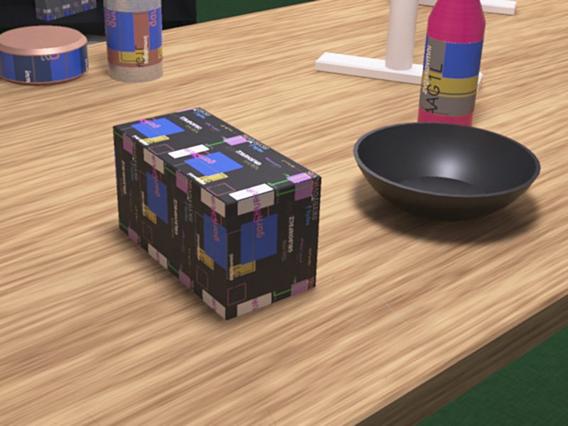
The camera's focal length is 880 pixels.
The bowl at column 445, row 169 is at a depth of 0.651 m.
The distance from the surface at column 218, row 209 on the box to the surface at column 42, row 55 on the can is 0.409 m.
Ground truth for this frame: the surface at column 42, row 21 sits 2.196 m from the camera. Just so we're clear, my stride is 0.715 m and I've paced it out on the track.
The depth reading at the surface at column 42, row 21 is 2.196 m.
